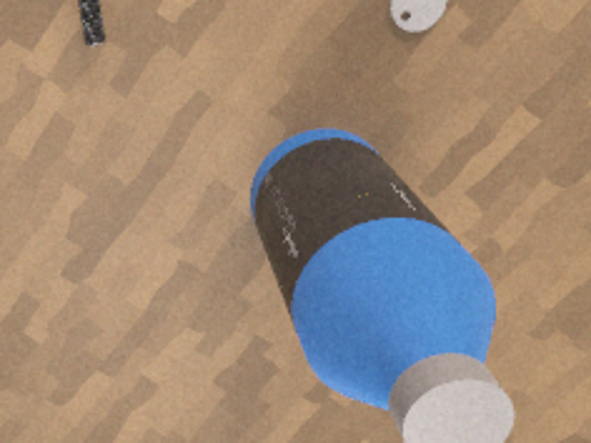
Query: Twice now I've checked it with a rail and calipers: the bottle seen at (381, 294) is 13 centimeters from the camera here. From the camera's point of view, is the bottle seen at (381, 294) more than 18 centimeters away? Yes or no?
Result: no
